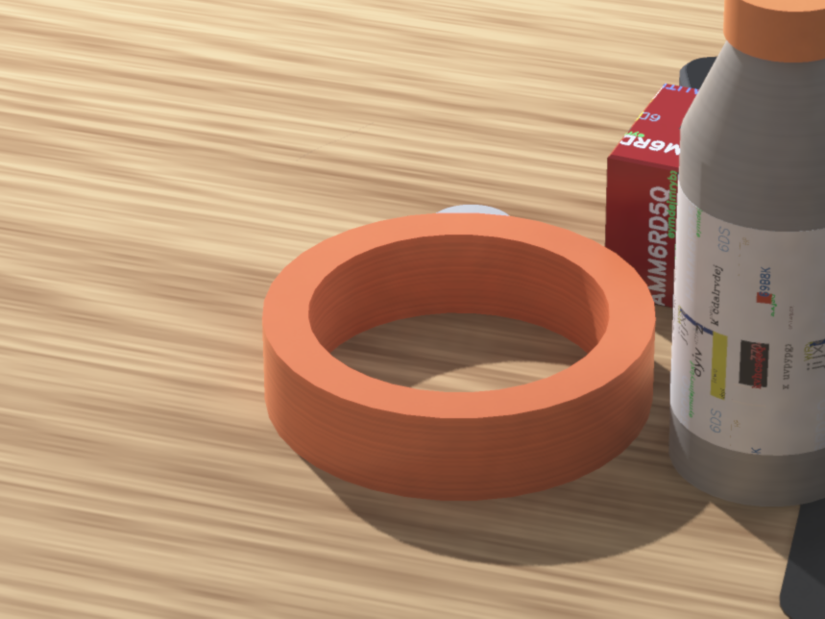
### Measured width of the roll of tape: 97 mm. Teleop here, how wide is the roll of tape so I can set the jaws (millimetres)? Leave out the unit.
97

